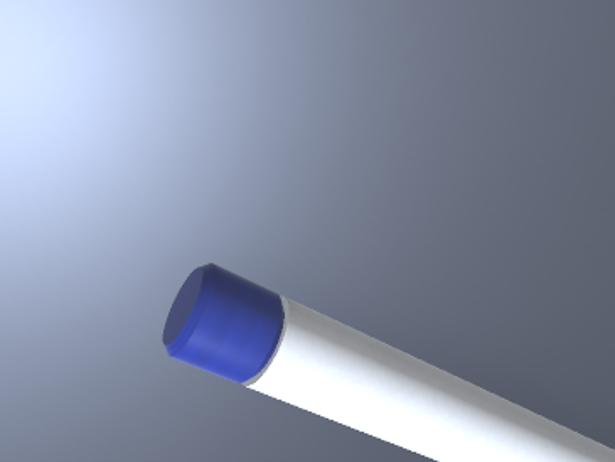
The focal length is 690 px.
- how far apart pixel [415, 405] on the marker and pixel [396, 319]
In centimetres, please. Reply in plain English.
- Roughly 1.2 centimetres in a straight line.
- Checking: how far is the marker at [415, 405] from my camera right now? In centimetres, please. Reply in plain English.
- 8.4 centimetres.
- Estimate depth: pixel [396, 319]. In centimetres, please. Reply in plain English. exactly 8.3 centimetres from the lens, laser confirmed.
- It's 8.3 centimetres away.
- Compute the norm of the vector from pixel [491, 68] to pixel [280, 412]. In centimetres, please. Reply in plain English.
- I get 5 centimetres.
